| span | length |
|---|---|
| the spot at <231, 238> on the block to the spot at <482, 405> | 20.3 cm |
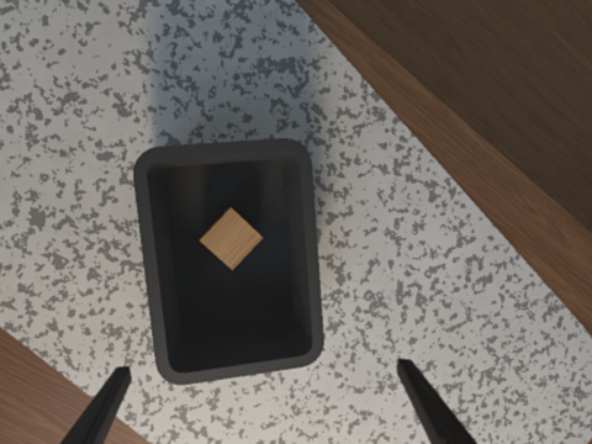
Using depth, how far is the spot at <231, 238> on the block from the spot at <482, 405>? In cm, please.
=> 20.3 cm.
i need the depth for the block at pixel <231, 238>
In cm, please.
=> Roughly 17.8 cm.
